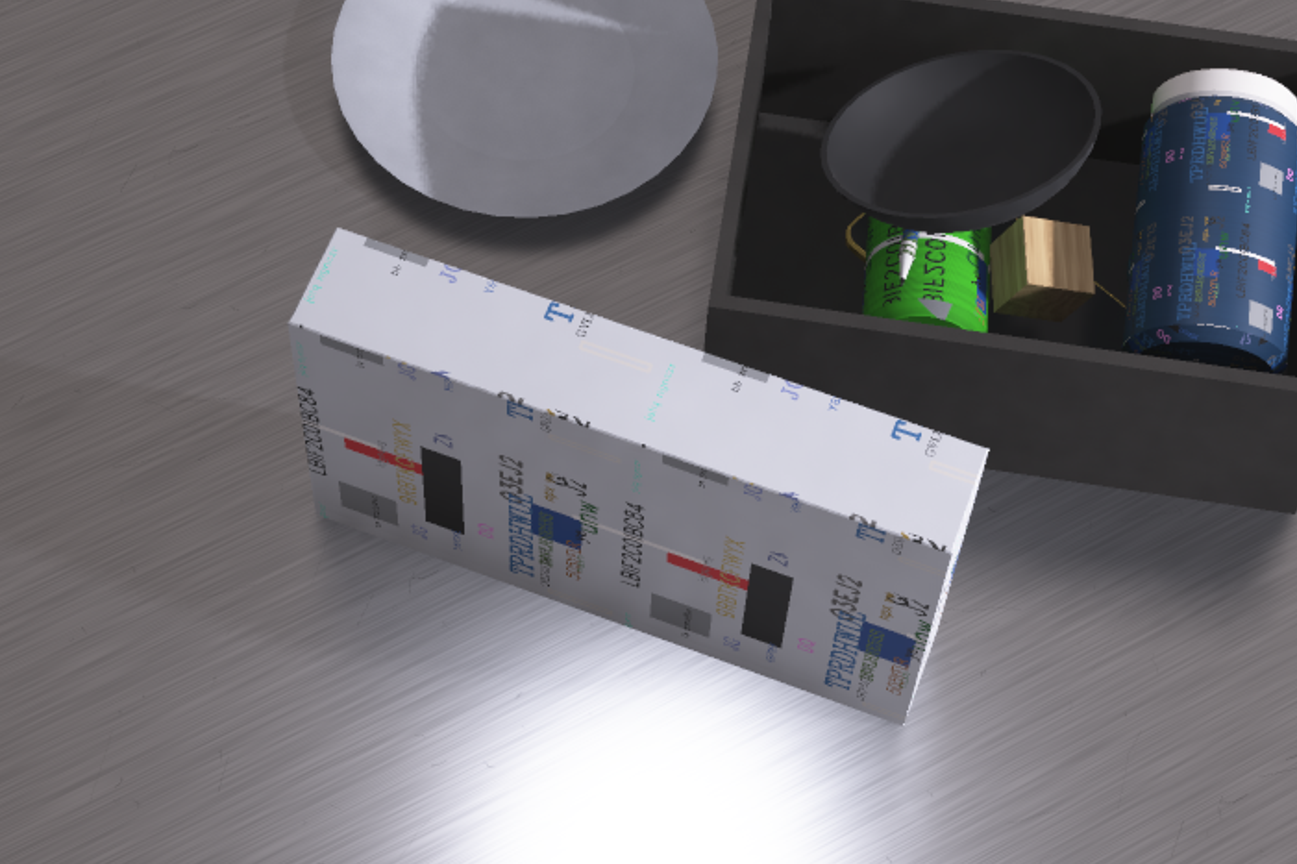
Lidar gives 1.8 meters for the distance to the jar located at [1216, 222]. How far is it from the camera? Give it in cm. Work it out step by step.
Distance ≈ 180.0 cm (your figure)
Answer: 180.0 cm
